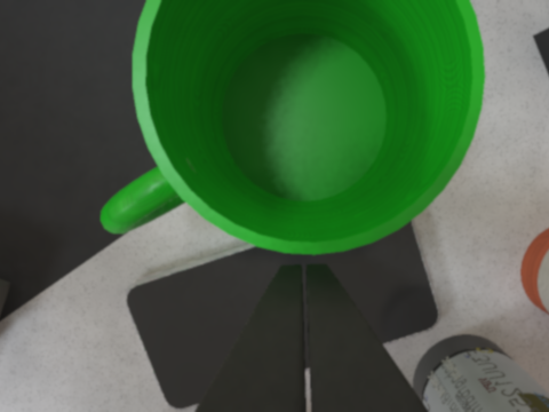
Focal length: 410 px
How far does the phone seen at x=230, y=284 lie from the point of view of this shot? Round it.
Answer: Around 20 centimeters
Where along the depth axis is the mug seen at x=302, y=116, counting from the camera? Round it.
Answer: Around 19 centimeters
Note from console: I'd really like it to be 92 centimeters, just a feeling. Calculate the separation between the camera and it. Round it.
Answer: Around 19 centimeters
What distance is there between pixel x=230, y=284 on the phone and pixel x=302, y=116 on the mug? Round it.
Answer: Around 9 centimeters
